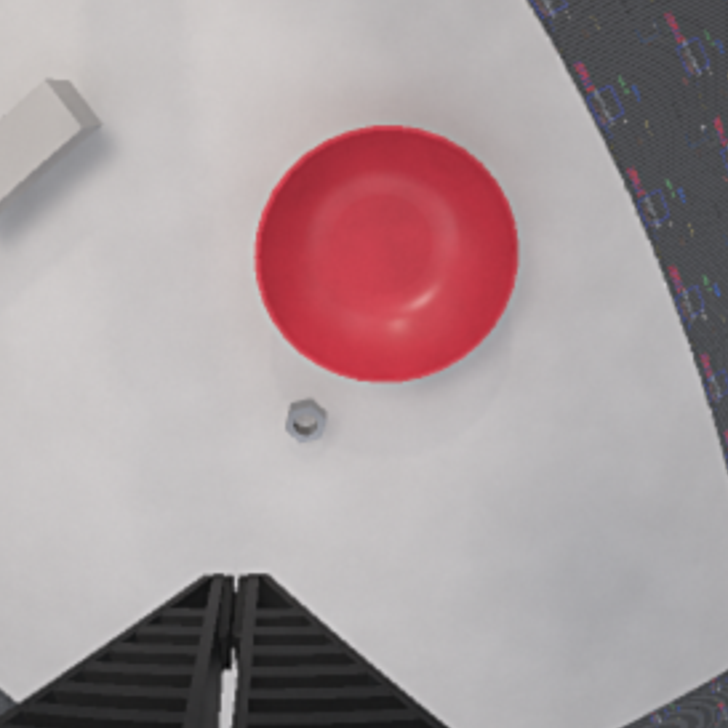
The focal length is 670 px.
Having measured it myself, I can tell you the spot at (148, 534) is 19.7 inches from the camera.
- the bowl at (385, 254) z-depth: 16.8 inches
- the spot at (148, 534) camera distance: 19.7 inches
